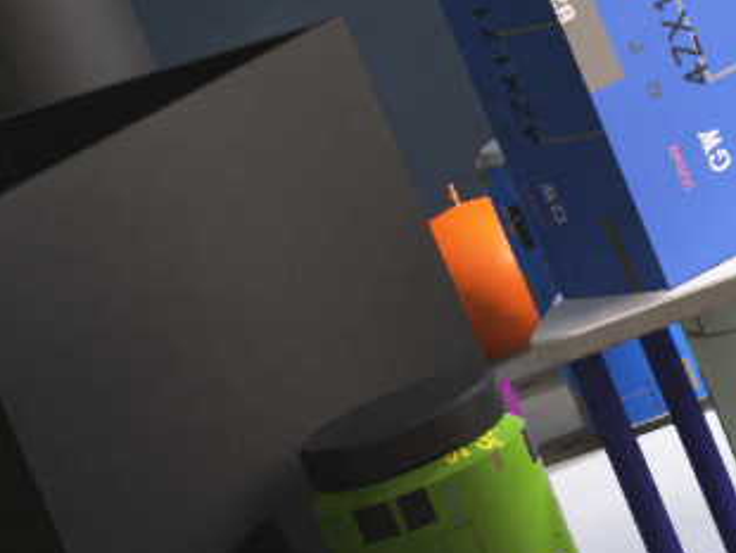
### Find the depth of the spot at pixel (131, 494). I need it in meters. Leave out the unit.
1.68

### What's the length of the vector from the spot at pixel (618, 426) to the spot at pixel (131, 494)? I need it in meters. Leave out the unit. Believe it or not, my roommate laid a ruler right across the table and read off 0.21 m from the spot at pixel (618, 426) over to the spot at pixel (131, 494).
0.21

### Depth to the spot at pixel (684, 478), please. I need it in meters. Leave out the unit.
1.91

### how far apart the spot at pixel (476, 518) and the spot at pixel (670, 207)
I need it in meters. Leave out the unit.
0.18

